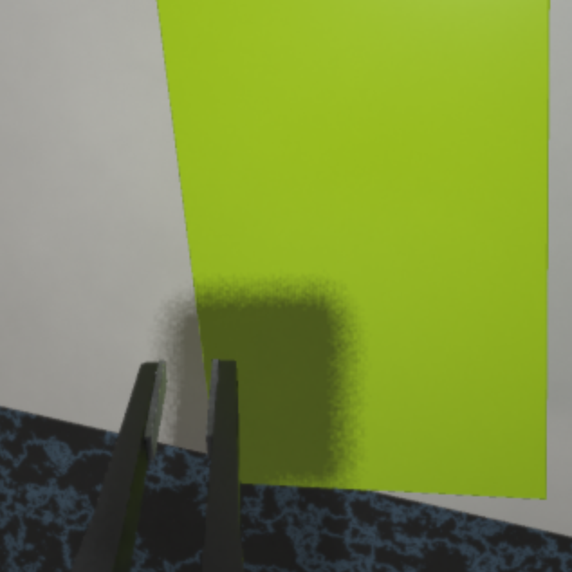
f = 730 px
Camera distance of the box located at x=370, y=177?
27.1 cm
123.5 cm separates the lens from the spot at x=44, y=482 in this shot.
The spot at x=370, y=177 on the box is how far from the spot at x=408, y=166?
1.3 cm
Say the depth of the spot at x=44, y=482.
123.5 cm
